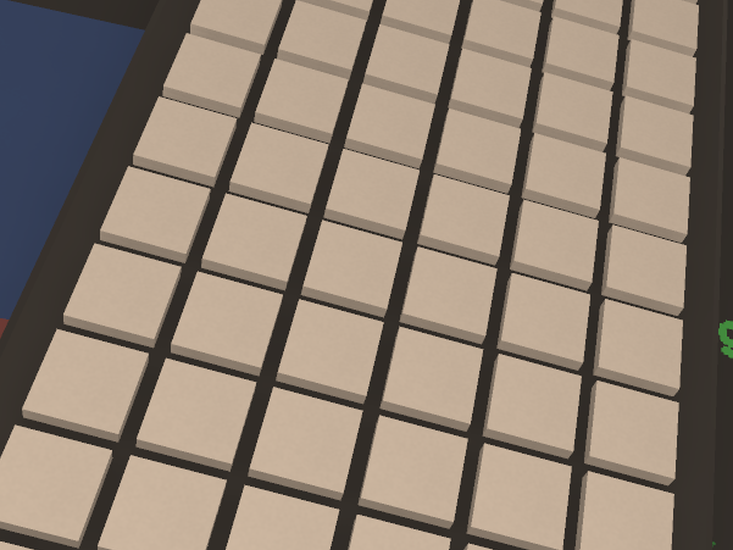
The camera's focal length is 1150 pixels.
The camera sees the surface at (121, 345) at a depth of 0.201 m.
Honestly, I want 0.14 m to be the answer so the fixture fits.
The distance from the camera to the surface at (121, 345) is 0.201 m.
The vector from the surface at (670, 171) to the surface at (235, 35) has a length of 0.098 m.
